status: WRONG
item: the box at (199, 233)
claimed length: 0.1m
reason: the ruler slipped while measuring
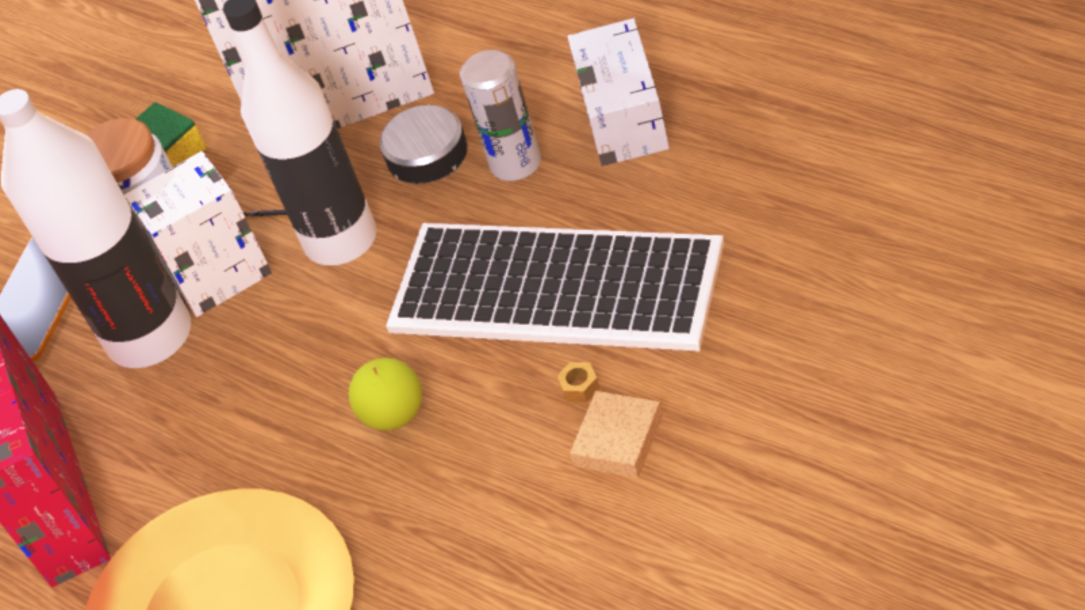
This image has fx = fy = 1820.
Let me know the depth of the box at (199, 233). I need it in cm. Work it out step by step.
Real size ≈ 13.5 cm
Edge pixels: (166, 172), (234, 294)
Size in the image = √((234 − 166)² + (294 − 172)²) = 140 px
Distance = focal length × real size ÷ size in the image = 1820 × 13.5 ÷ 140 = 175.5 cm
